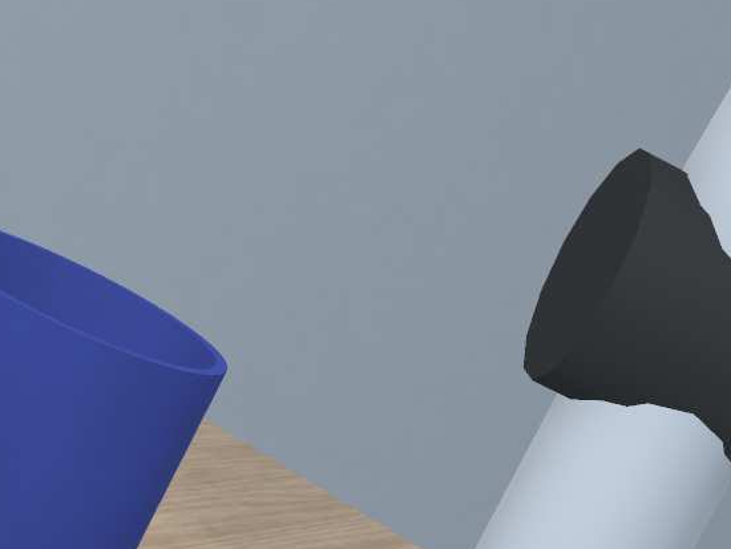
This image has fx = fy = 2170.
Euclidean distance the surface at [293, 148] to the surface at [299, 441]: 64.7cm.
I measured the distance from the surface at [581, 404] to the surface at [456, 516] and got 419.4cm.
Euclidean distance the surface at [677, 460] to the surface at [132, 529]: 19.3cm.
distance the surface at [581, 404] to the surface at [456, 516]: 419.4cm.
